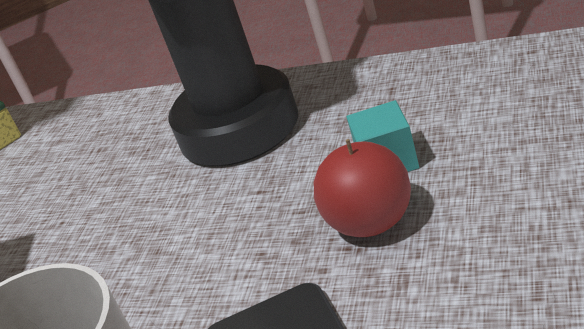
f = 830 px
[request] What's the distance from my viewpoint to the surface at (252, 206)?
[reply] approx. 58.3 centimetres
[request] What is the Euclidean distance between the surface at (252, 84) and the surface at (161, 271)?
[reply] approx. 16.4 centimetres
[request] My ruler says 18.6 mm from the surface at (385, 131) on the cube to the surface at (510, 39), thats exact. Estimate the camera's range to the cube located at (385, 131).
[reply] approx. 54.7 centimetres
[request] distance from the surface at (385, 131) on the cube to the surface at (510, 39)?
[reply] About 18.6 centimetres, going by the photo. Is 18.6 mm a typo?
